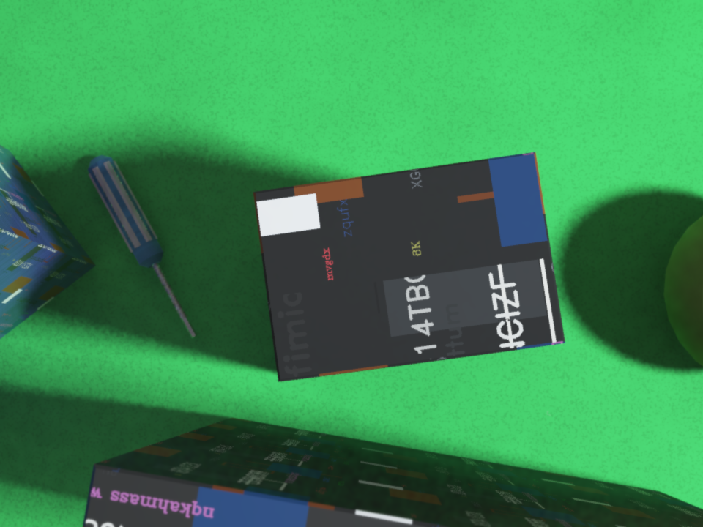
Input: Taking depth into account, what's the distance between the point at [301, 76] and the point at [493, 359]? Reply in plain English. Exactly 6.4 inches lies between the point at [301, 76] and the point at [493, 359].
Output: From what you told me, 6.4 inches.
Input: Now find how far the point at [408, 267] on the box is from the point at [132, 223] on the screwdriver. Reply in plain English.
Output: It comes to 7.8 inches.
